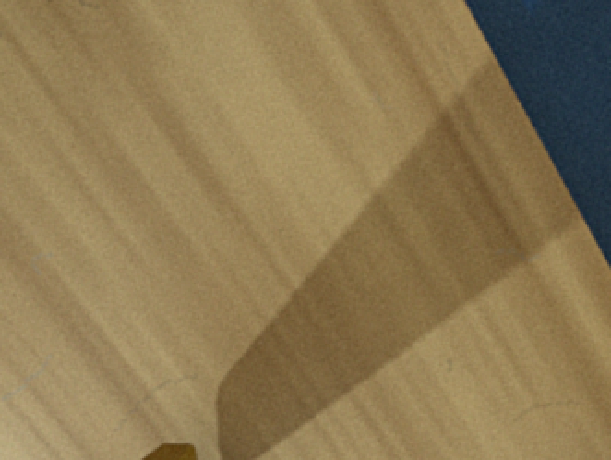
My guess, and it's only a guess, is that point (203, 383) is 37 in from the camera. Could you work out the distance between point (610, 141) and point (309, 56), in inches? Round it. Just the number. 2
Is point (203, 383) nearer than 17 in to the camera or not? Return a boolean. True
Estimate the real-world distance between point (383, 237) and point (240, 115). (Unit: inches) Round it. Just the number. 1
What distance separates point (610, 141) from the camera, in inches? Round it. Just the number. 4
